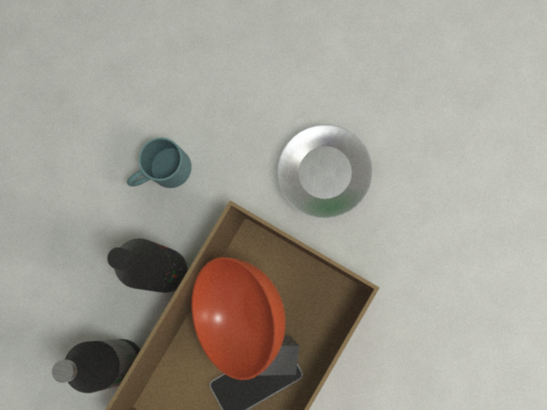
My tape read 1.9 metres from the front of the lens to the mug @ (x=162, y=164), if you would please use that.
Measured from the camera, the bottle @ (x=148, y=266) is 1.6 metres away.
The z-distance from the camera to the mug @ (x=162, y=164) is 1.9 metres.
